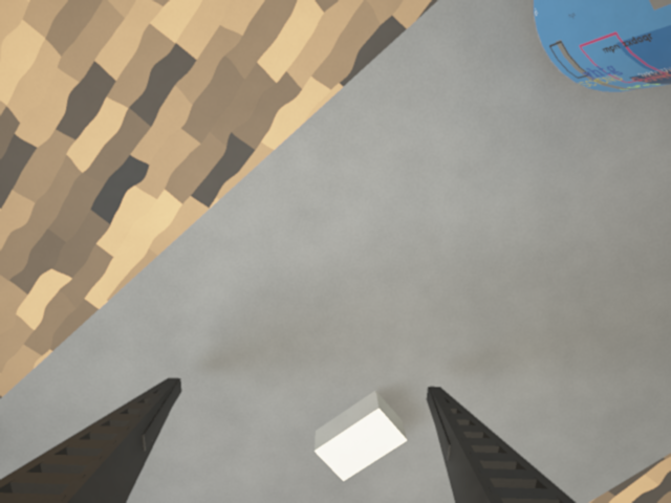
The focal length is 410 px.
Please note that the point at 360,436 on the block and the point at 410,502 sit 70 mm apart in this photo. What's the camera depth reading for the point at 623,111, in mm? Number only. 183
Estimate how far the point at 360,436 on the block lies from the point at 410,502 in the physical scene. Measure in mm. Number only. 70
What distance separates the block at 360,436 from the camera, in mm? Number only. 211
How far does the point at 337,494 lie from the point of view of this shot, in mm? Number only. 240
